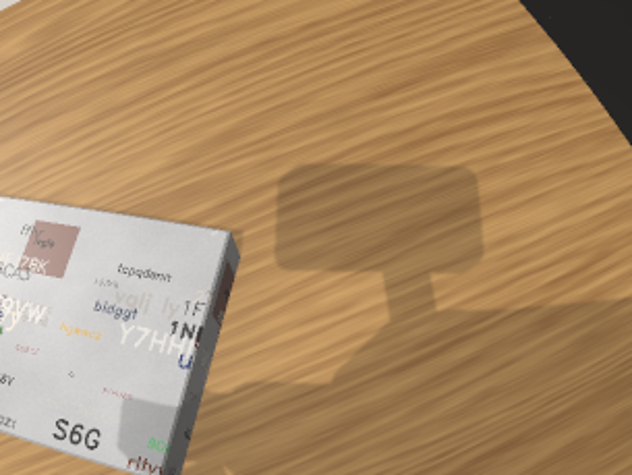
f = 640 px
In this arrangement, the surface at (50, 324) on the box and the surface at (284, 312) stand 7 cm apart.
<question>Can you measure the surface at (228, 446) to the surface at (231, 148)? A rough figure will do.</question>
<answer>10 cm</answer>
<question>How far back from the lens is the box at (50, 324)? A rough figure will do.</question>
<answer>17 cm</answer>
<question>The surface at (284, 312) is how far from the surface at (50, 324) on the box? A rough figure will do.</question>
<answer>7 cm</answer>
